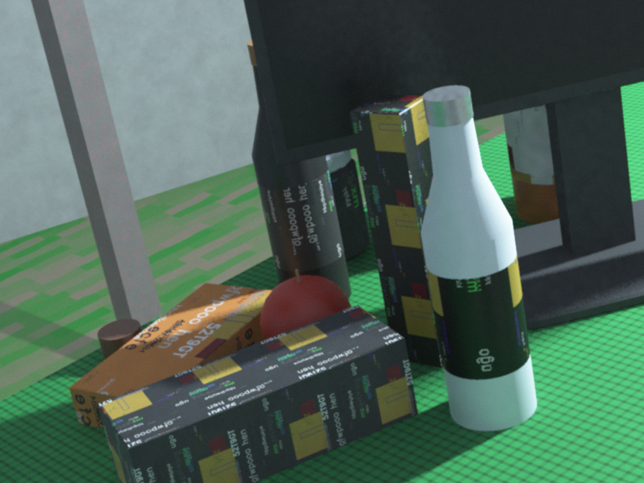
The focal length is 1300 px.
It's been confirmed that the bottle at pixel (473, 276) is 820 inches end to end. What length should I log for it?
I think there's been a mix-up: it looks like 9.3 inches, not 820 inches.
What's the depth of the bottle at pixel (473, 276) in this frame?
~32.7 inches
